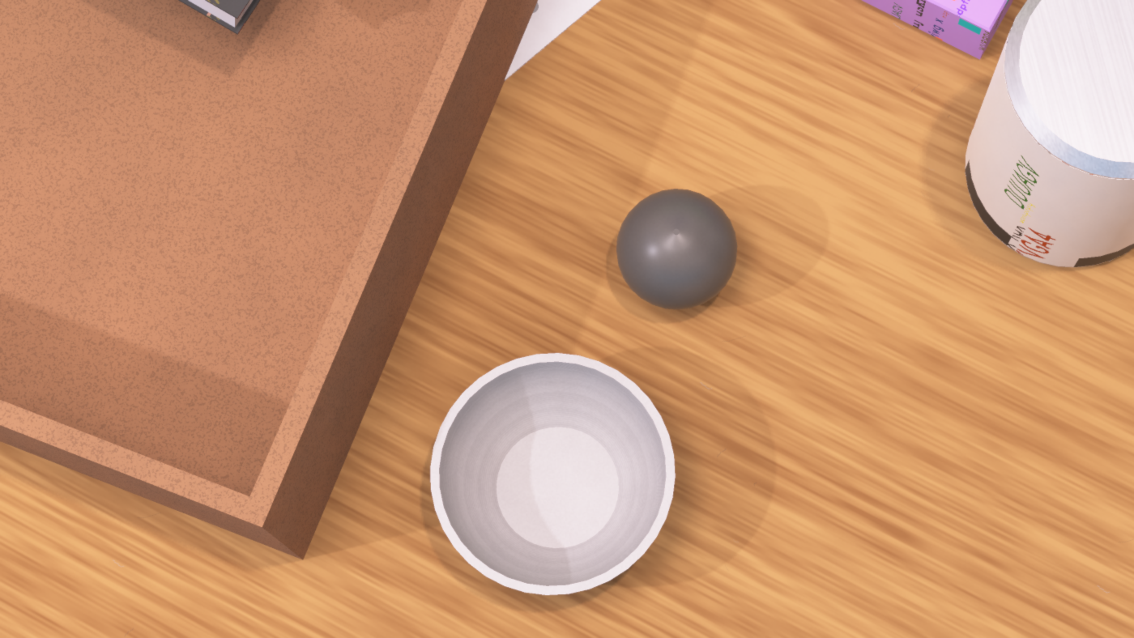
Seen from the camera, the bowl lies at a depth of 75.8 cm.
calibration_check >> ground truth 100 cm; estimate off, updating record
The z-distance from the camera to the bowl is 100 cm.
